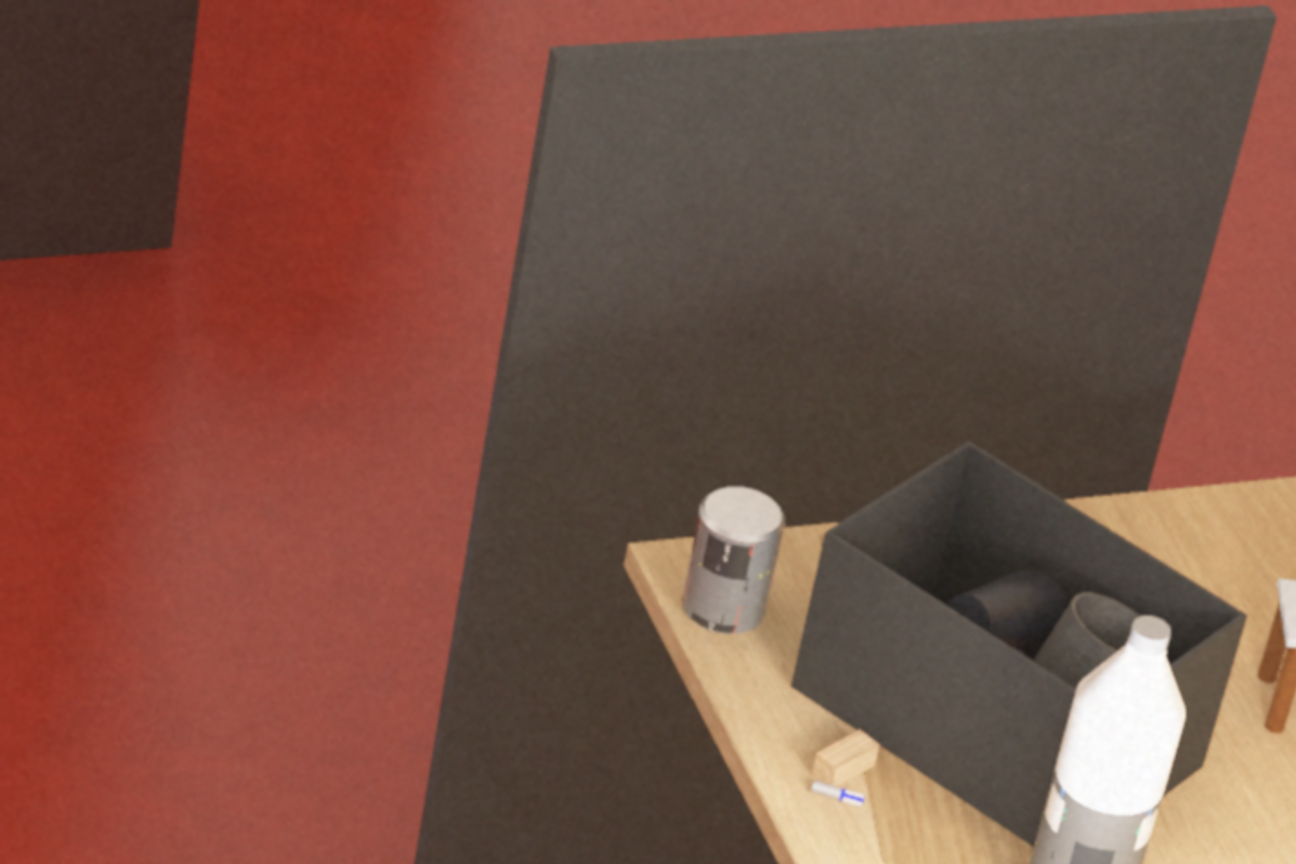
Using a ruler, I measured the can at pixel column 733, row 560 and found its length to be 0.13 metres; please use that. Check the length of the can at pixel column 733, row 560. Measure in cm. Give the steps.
True span = 13.0 cm, as given
No estimate is needed, so the answer is 13.0 cm.
